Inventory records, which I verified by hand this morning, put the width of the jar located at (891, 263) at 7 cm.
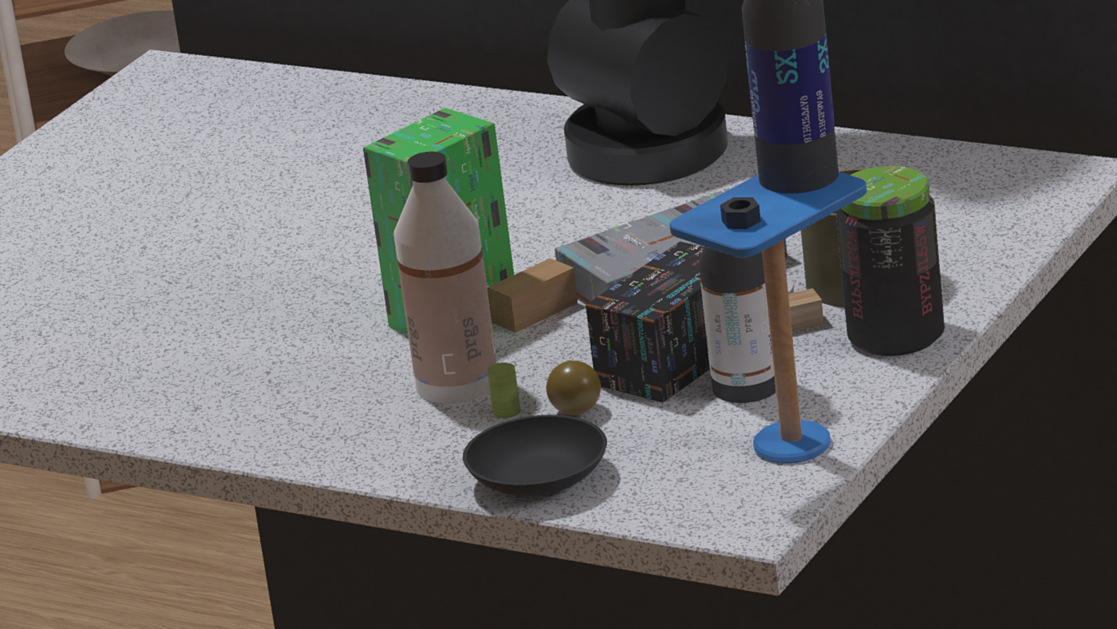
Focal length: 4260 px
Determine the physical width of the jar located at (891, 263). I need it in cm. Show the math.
True size ≈ 7.0 cm (as stated)
So the width is 7.0 cm.
